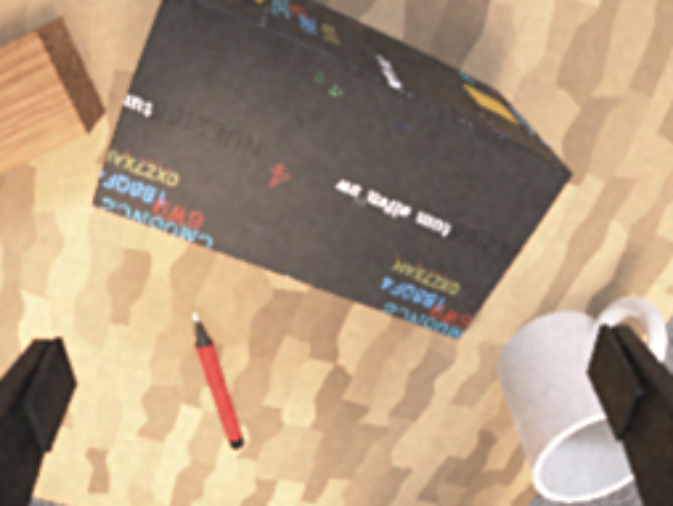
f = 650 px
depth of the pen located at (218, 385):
33.4 centimeters
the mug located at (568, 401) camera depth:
28.5 centimeters
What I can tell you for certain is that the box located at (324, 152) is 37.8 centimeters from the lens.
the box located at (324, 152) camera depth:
37.8 centimeters
